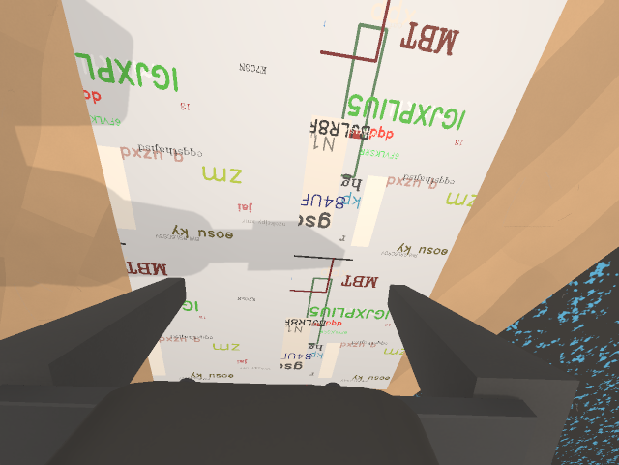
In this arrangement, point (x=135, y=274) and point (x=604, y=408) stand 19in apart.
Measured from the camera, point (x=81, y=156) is 5in away.
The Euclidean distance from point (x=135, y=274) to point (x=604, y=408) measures 19in.
